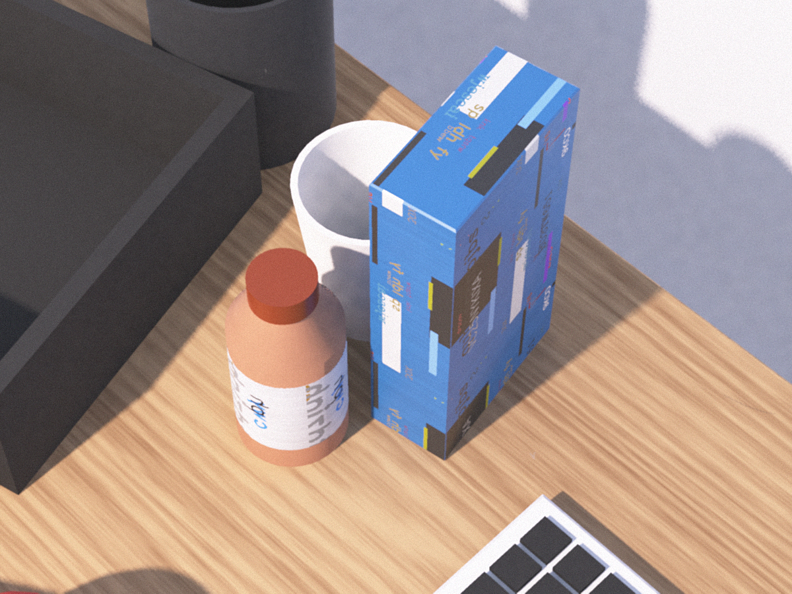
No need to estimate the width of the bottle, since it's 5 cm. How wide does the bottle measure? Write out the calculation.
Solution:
Actual size ≈ 5.0 cm (from the question)
So the width is 5.0 cm.
